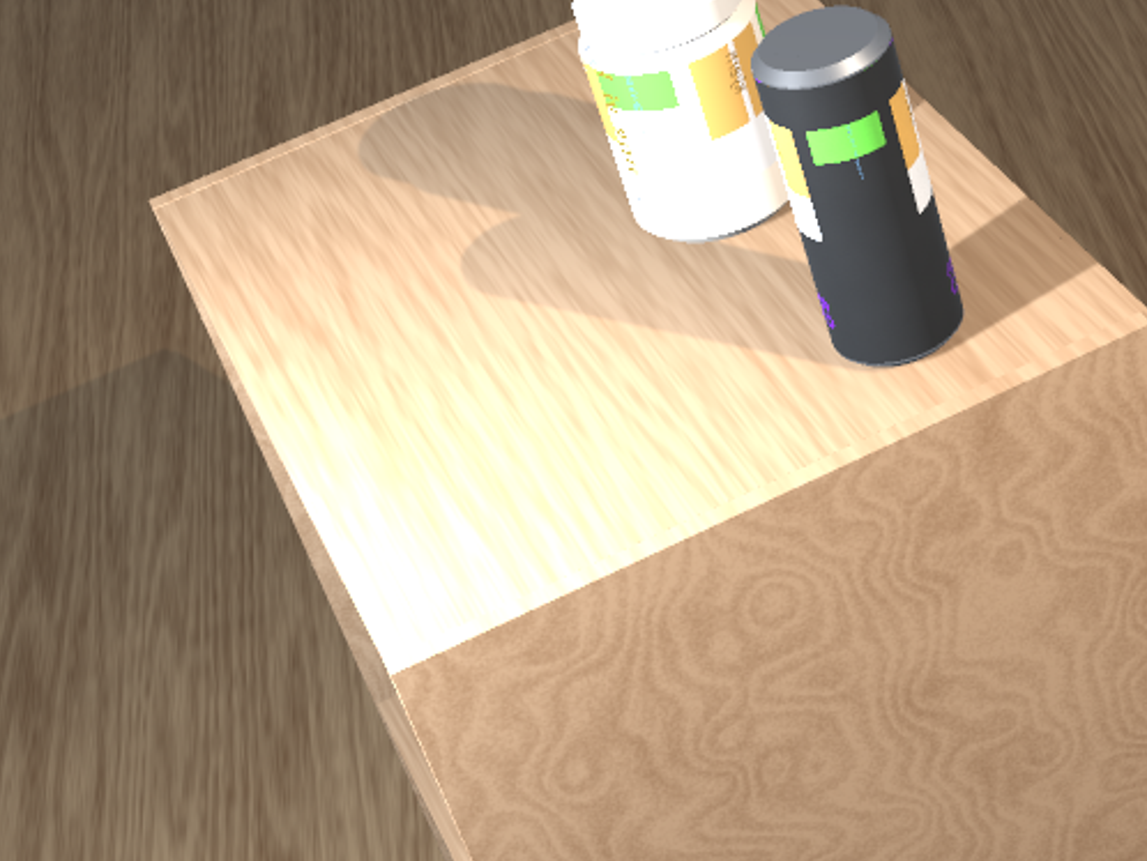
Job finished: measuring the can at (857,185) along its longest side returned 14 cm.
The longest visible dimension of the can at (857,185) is 14 cm.
